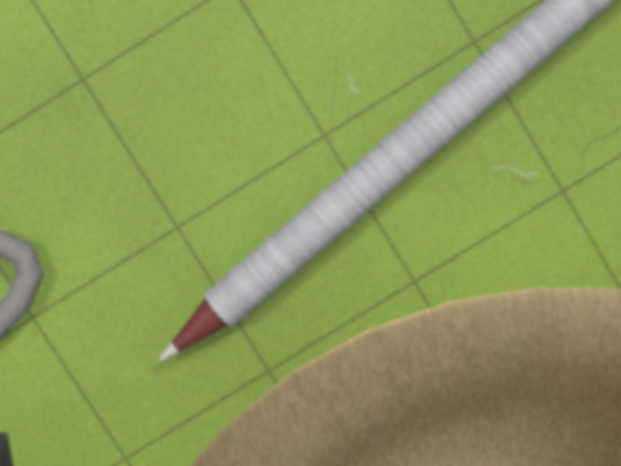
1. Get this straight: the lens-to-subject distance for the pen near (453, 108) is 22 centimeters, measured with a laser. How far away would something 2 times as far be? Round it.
44 centimeters
